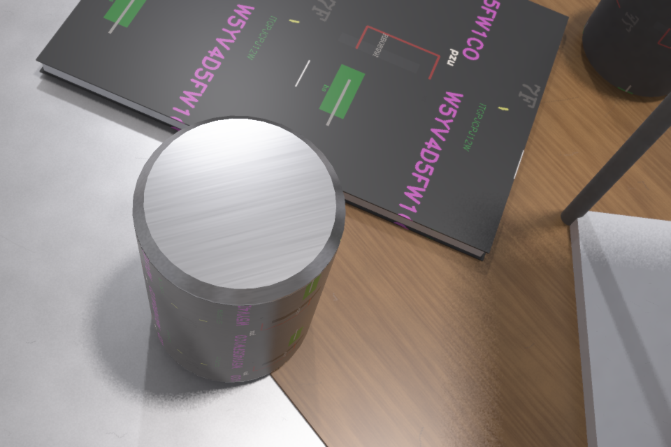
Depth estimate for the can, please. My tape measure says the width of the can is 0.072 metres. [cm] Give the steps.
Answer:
Physical size ≈ 7.2 cm (your figure)
Edges: (142, 266), (344, 227)
Size in the image = √((344 - 142)² + (266 - 227)²) = 206 px
Focal length ≈ 780 px
Depth = focal length × physical size / size in the image = 780 × 7.2 / 206 = 27.3 cm
